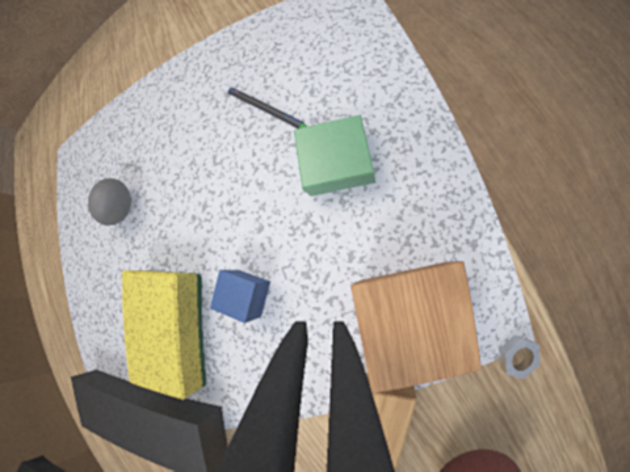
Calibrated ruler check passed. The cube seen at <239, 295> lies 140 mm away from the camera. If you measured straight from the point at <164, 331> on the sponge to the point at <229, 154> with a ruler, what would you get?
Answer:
about 104 mm
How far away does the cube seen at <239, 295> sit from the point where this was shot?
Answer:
140 mm
